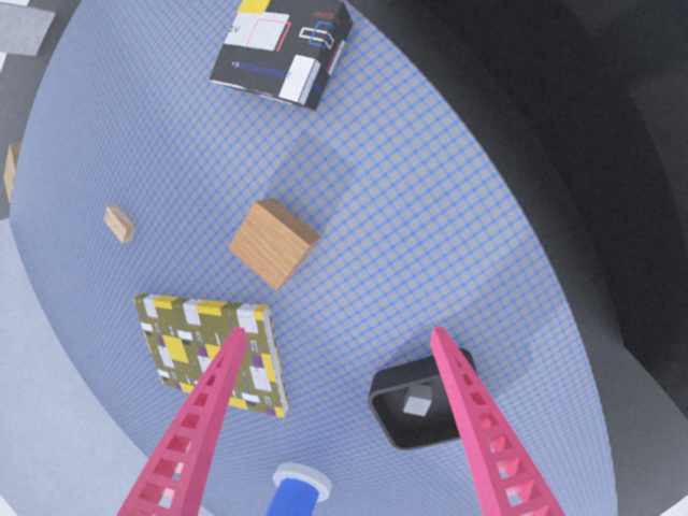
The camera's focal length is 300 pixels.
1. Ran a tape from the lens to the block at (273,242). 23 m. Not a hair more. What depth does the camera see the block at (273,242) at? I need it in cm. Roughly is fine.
About 23 cm, going by the photo. Is 23 m a typo?
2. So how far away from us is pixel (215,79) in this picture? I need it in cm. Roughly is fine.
About 20 cm.
